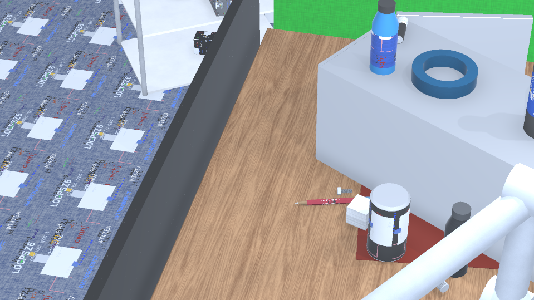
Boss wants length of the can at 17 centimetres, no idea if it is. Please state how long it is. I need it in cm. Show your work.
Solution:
Depth ≈ 179.0 cm
Opposite edges: (385, 261), (391, 183)
Span in the image = √((391 - 385)² + (261 - 183)²) = 78 px
Focal length ≈ 1100 px
True span = depth · span in the image / focal length = 179.0 · 78 / 1100 = 12.7 cm
